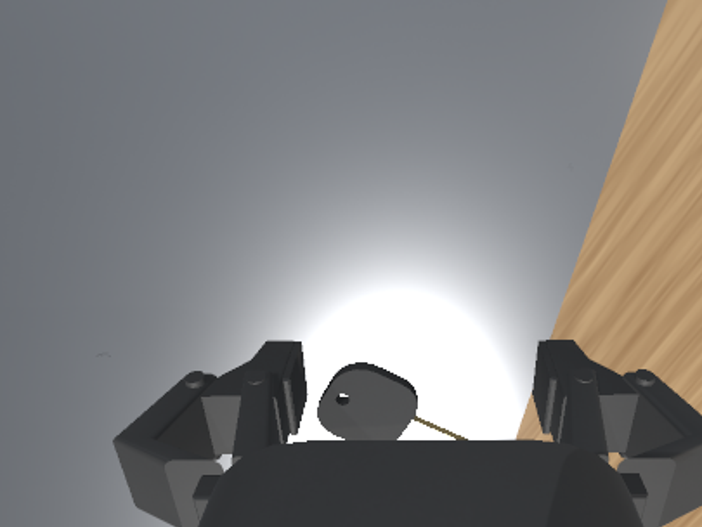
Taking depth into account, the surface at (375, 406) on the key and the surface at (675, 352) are 9 centimetres apart.
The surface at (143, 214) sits 14 centimetres from the camera.
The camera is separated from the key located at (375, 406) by 16 centimetres.
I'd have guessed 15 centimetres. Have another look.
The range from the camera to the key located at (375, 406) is 16 centimetres.
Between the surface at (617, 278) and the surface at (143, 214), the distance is 13 centimetres.
